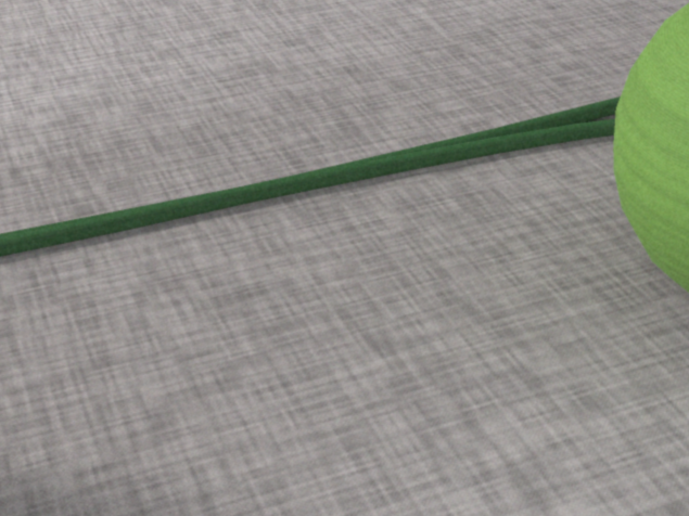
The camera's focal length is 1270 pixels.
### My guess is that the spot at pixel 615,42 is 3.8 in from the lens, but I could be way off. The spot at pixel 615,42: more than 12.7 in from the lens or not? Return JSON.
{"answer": true}

